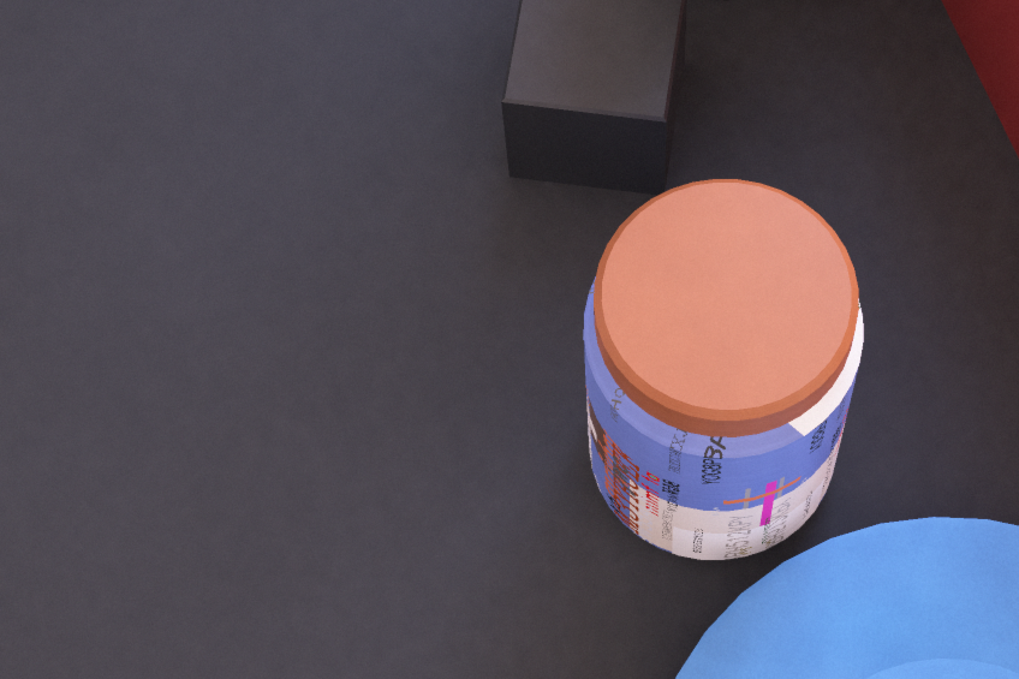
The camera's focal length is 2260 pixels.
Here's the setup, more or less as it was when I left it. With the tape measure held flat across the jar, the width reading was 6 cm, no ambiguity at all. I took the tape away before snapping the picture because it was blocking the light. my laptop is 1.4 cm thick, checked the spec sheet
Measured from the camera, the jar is 48 cm away.
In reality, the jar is 6 cm wide.
